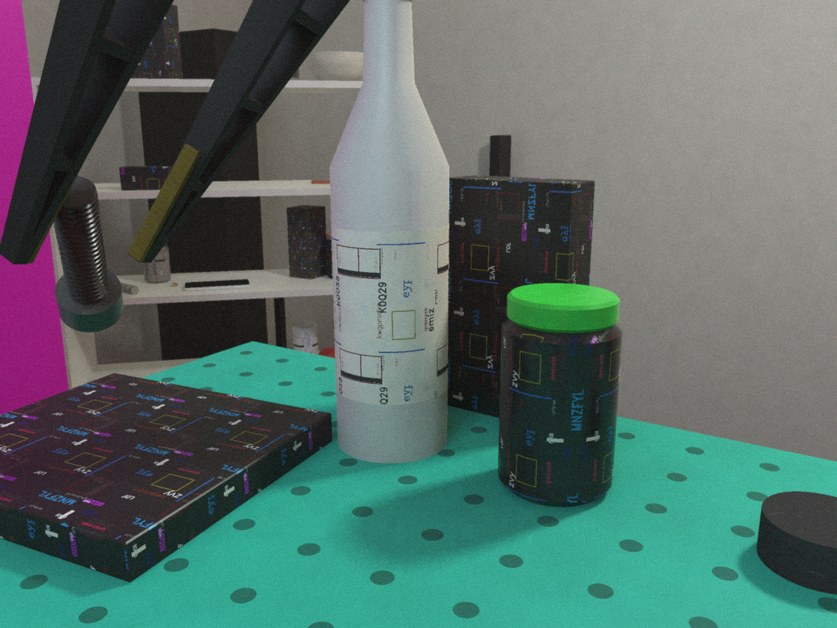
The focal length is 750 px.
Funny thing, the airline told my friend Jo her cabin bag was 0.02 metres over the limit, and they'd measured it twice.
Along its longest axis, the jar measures 0.127 metres.
